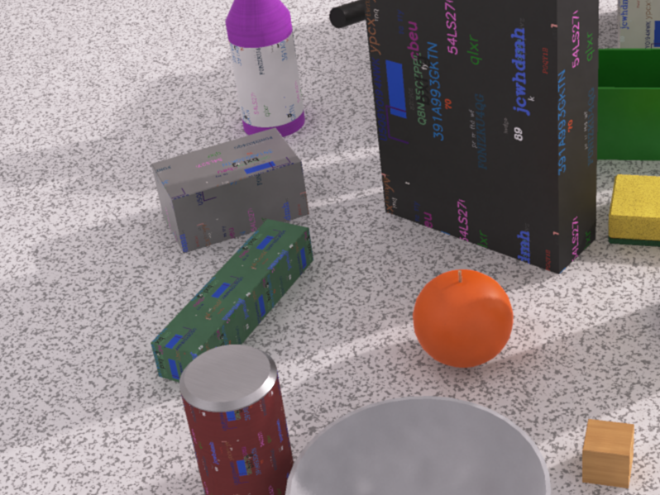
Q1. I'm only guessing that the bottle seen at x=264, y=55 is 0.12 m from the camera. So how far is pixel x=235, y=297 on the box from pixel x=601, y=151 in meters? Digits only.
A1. 0.411

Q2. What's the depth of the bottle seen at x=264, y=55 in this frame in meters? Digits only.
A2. 1.265

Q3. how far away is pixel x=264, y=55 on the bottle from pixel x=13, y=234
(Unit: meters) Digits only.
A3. 0.309

